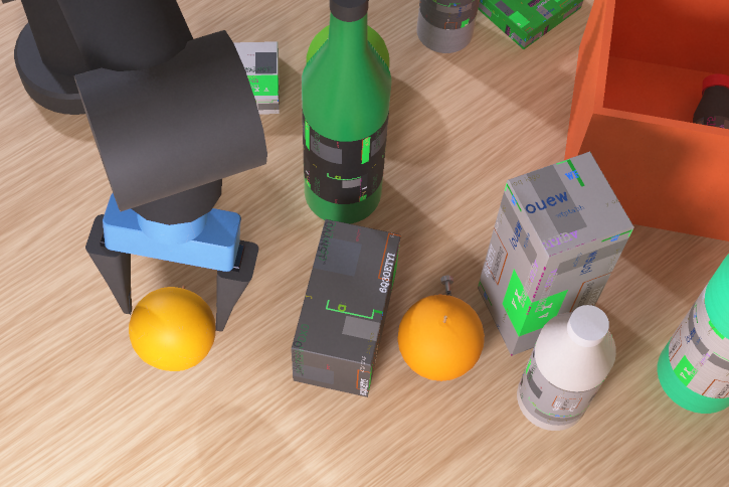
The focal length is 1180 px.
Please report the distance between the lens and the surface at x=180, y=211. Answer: 81.1 cm
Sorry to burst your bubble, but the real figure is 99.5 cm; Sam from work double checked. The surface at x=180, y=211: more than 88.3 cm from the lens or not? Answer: Yes
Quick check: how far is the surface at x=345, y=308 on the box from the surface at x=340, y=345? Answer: 4.3 cm
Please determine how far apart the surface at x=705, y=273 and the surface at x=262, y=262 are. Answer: 51.4 cm
